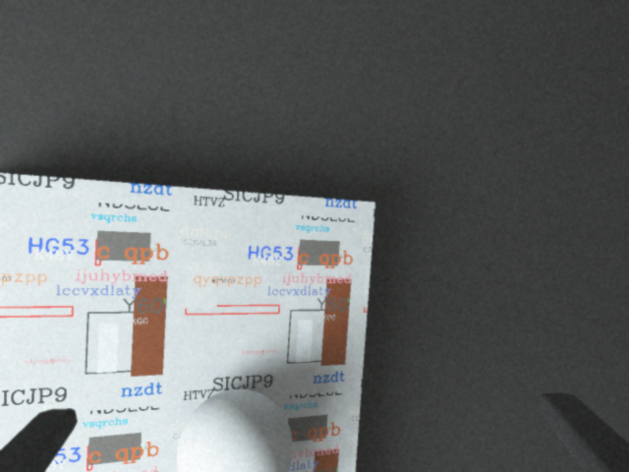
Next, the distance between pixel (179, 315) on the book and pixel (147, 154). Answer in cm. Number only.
5.8
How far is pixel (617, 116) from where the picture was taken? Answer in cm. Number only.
23.1
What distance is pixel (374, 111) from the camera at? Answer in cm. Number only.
18.5
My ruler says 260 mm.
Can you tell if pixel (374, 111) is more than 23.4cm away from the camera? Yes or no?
Yes
